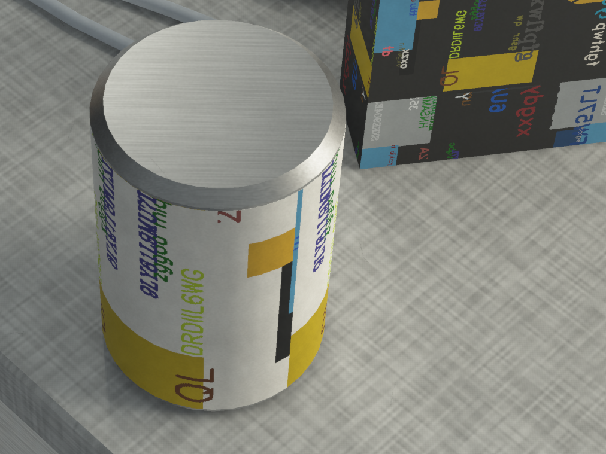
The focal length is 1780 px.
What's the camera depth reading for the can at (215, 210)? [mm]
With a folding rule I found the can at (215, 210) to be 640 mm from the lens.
640
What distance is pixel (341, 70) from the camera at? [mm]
877
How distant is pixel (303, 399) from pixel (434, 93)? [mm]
154
